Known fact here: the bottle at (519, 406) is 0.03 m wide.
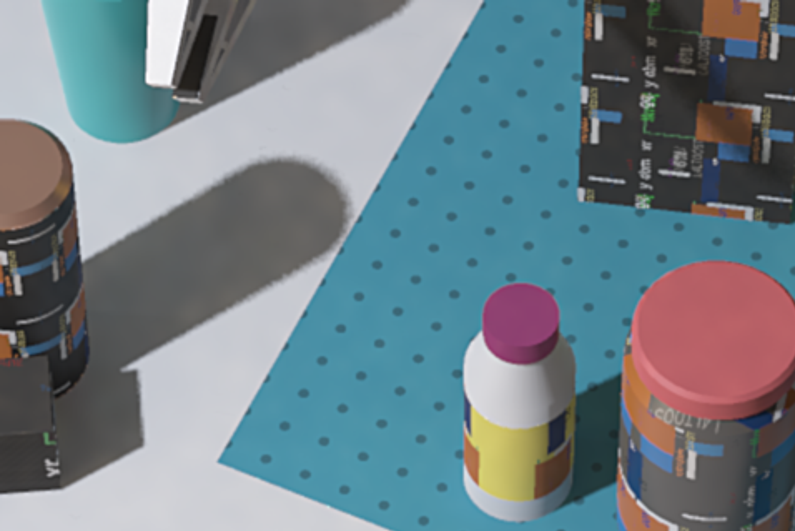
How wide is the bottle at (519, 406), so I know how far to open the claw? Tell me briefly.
0.03 m, going by the figure you gave.
